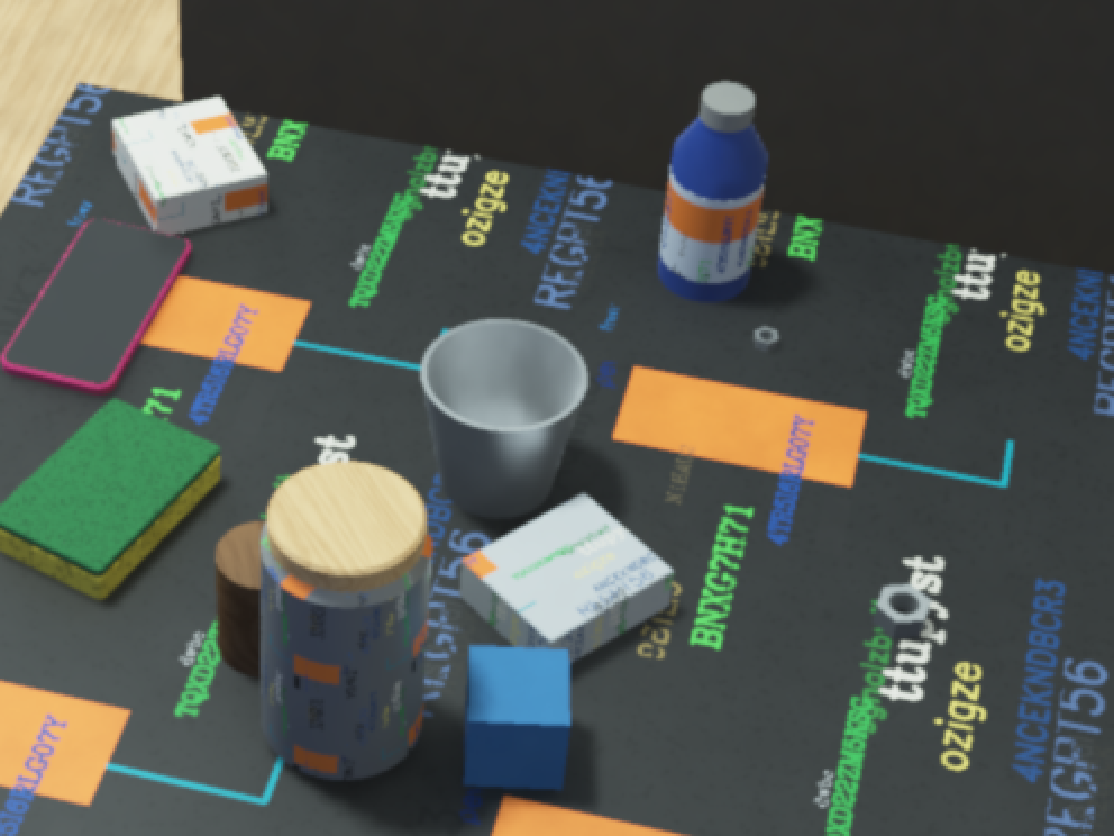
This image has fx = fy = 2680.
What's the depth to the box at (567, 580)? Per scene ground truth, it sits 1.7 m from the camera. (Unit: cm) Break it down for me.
Distance from the camera = 170.0 cm (given)
Answer: 170.0 cm
